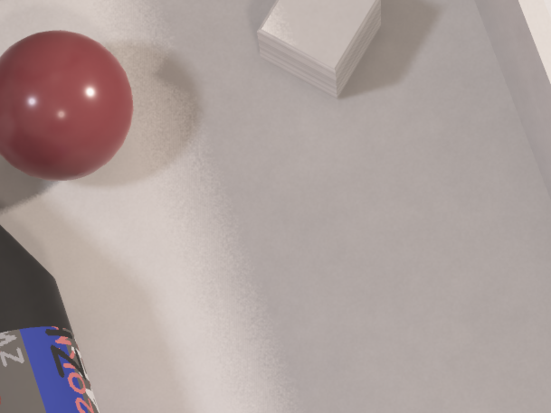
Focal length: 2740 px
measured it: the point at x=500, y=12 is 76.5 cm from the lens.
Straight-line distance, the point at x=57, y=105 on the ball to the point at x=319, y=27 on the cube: 7.9 cm.
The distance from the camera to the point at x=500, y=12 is 76.5 cm.
